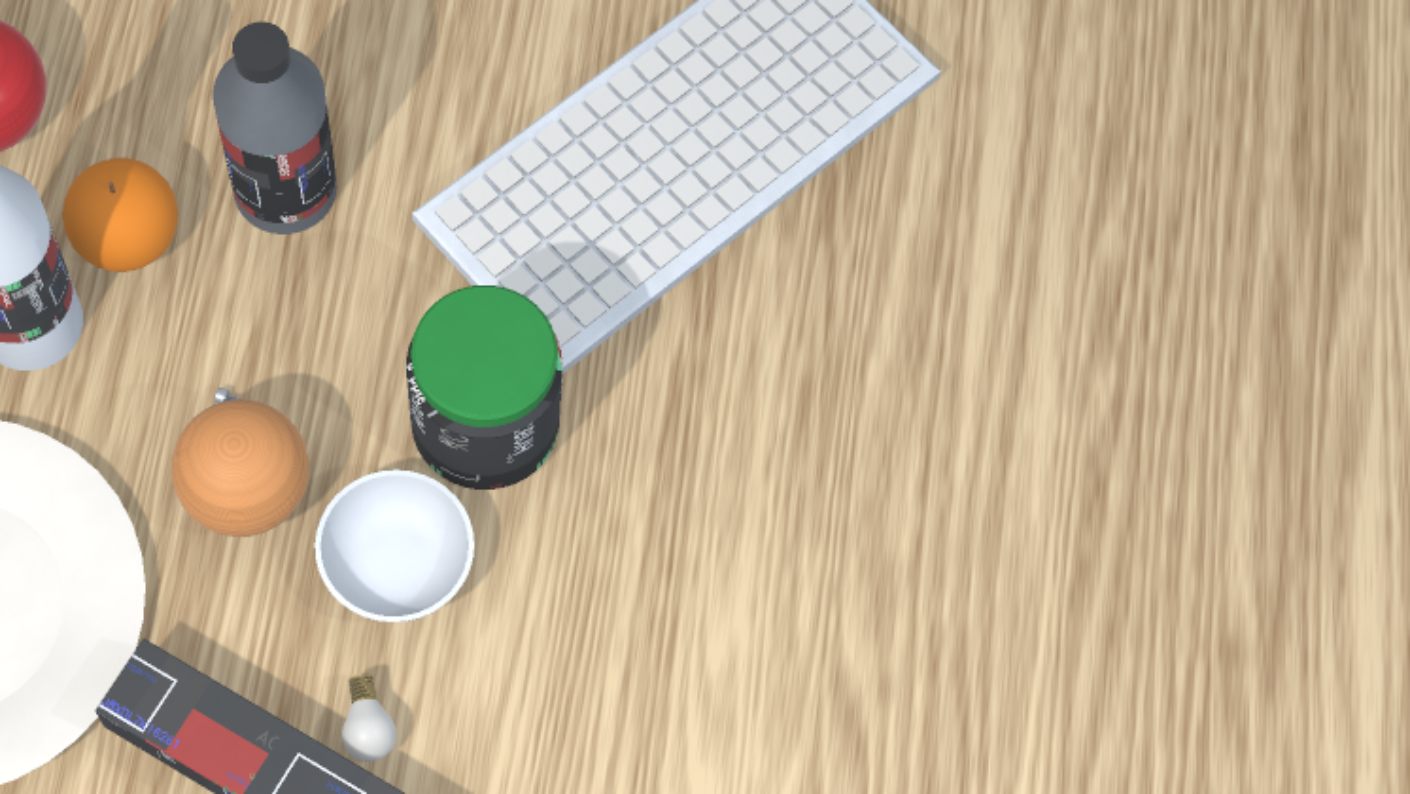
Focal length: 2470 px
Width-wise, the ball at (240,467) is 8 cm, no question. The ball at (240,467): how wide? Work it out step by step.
Real span = 8.0 cm (from the question)
Answer: 8.0 cm
